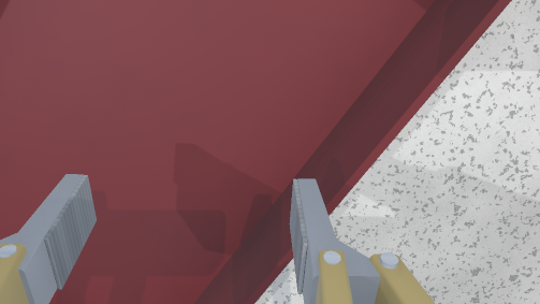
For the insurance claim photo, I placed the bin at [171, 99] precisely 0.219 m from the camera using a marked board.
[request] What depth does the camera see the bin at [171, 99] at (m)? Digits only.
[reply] 0.219
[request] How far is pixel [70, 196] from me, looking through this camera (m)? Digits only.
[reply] 0.149
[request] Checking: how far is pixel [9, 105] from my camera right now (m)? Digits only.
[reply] 0.216
